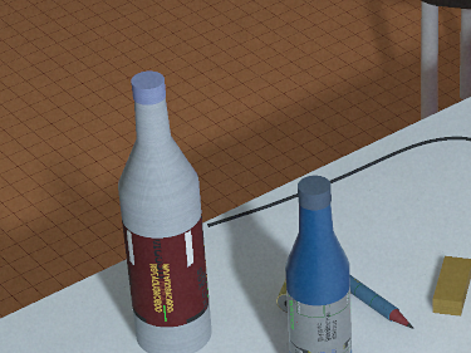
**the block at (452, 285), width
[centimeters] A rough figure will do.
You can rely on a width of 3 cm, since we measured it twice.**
3 cm

